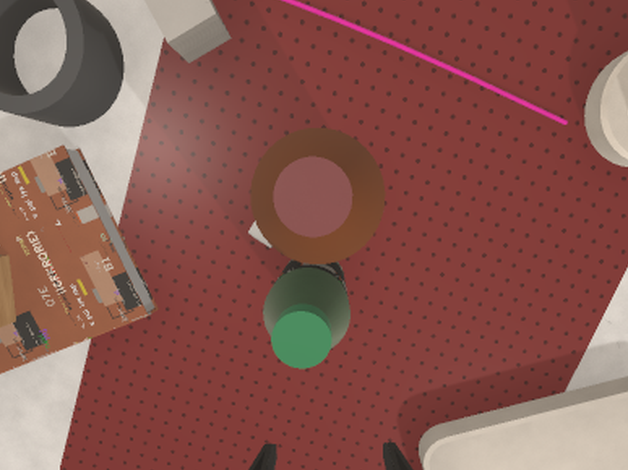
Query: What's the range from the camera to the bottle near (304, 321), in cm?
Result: 17.7
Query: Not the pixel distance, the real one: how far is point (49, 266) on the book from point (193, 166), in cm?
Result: 14.3
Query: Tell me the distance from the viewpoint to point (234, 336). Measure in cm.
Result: 32.2
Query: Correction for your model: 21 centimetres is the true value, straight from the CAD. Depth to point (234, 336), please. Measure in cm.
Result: 21
